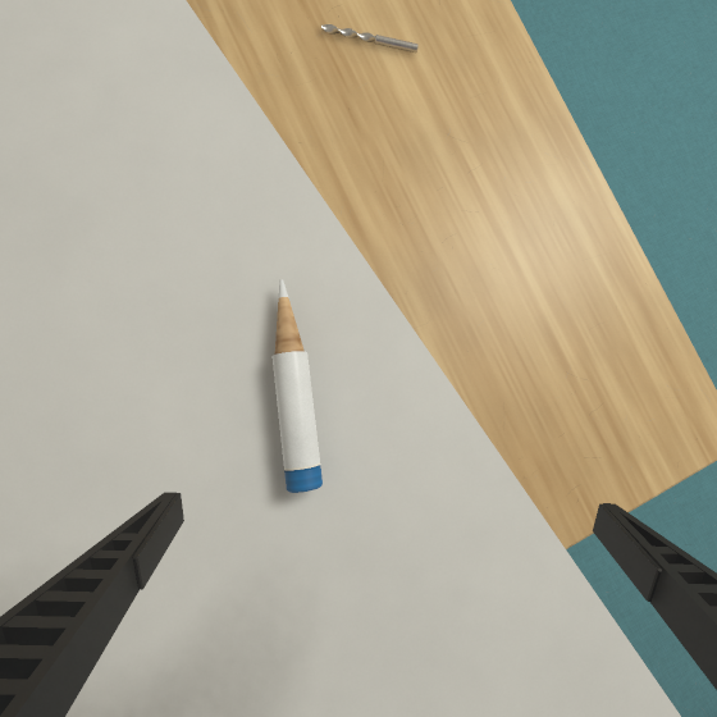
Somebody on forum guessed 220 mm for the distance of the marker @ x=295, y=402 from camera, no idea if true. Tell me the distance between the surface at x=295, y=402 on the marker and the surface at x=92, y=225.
Around 148 mm.
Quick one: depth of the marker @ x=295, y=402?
It's about 201 mm away.
